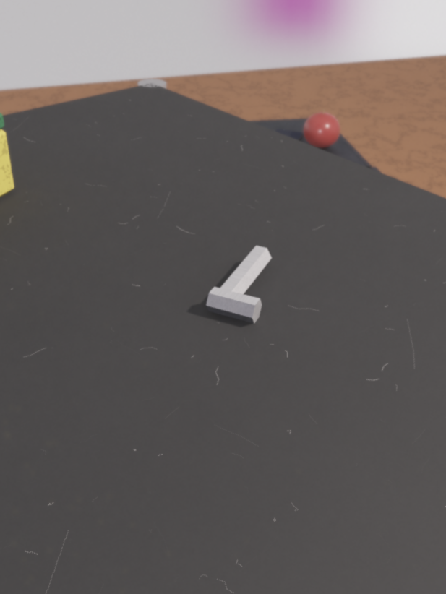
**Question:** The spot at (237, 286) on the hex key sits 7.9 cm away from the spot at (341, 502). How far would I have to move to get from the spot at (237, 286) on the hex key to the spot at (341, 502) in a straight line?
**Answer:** 7.9 cm

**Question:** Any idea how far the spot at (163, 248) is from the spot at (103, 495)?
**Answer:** 10.7 cm

